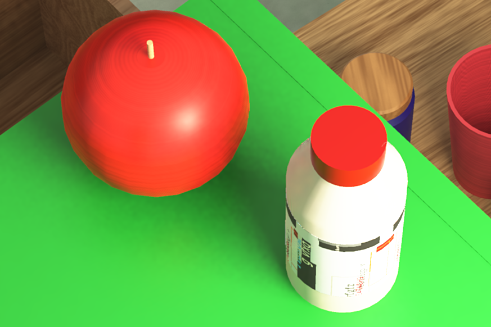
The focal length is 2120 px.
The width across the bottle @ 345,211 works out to 4.8 cm.
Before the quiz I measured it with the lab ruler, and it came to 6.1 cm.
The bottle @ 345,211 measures 6.1 cm across.
